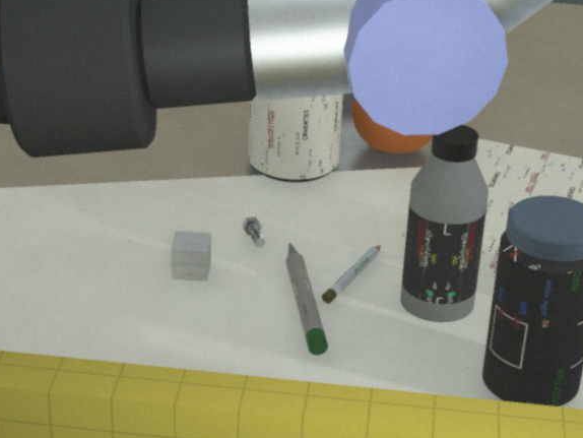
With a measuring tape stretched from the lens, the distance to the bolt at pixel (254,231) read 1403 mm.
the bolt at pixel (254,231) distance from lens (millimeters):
1403
